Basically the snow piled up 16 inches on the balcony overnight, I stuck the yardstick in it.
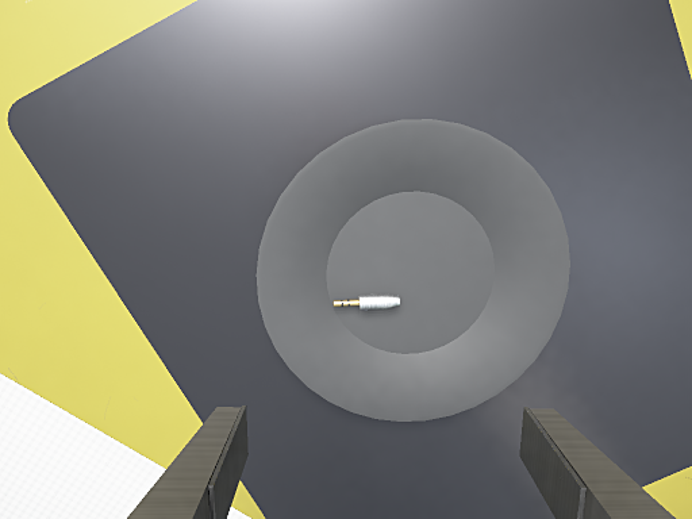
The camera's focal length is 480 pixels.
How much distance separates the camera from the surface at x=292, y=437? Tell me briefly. Its depth is about 11 inches.
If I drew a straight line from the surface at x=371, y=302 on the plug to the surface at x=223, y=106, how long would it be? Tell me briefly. Straight line: 5 inches.
